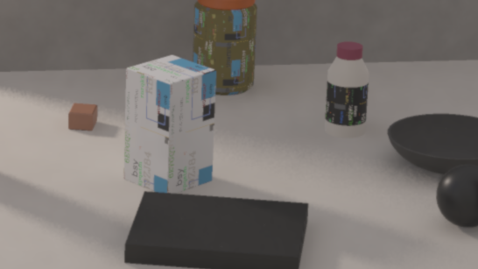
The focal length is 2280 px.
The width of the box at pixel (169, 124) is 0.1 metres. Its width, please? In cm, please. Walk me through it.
Real size = 10.0 cm (as stated)
No estimate is needed, so the answer is 10.0 cm.
